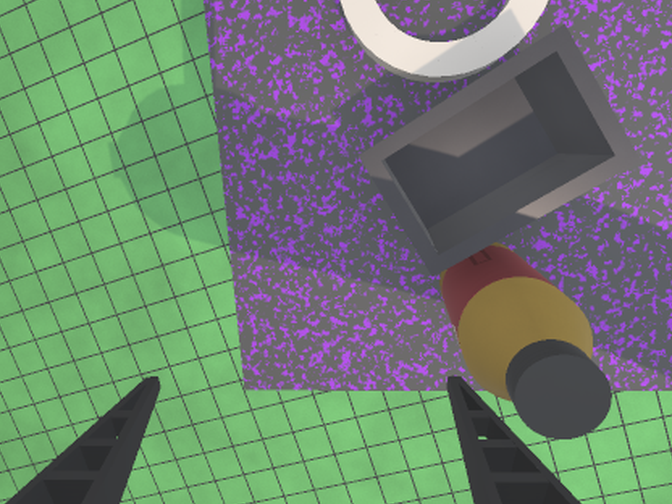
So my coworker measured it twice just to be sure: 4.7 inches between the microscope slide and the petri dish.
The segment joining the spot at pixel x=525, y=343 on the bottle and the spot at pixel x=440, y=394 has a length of 6.2 inches.
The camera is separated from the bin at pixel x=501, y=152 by 11.1 inches.
